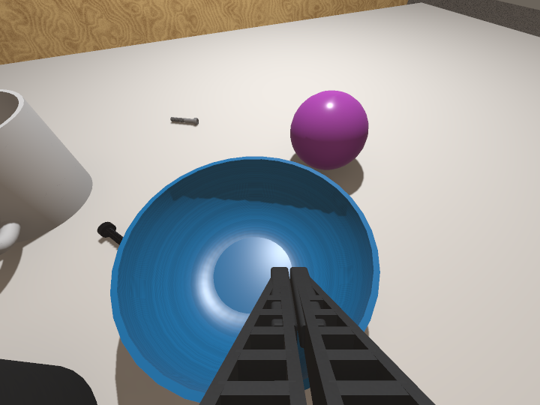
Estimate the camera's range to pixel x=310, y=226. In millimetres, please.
169
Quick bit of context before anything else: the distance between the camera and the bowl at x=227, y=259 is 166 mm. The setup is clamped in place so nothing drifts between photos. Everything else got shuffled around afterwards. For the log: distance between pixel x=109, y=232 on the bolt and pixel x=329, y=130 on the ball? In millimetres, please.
182
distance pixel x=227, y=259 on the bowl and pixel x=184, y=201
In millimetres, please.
51
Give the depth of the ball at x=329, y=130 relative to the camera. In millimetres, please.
177
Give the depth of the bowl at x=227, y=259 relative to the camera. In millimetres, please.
166
